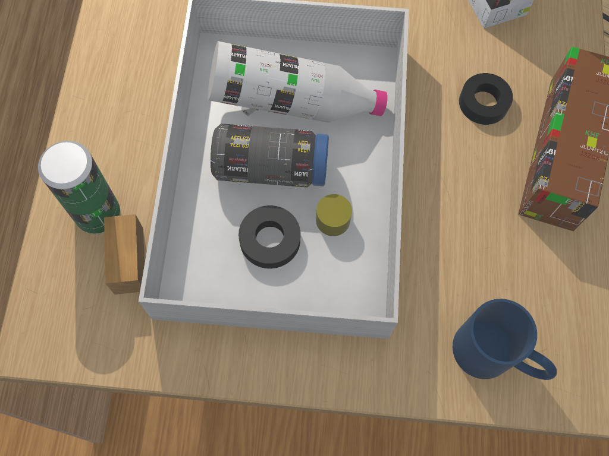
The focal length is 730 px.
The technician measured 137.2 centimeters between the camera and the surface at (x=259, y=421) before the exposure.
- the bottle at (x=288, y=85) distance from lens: 69.8 centimeters
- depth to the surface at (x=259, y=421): 137.2 centimeters
